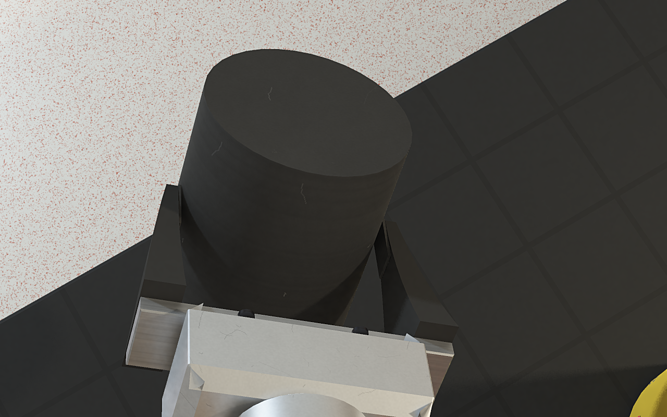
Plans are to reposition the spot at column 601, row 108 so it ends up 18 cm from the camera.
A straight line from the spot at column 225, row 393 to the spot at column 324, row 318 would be 9.5 cm long.
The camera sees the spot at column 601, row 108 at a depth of 62.9 cm.
